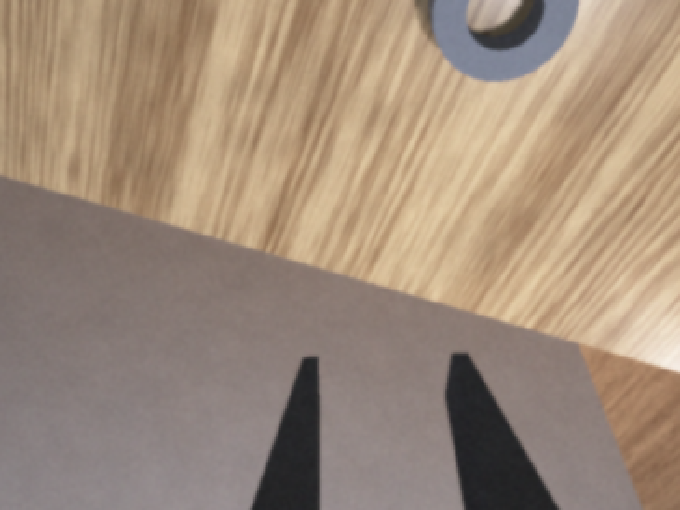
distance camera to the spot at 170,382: 70 cm.
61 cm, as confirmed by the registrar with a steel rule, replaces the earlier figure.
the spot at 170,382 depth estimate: 61 cm.
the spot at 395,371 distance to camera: 73 cm.
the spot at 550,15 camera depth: 23 cm.
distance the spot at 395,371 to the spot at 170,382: 26 cm.
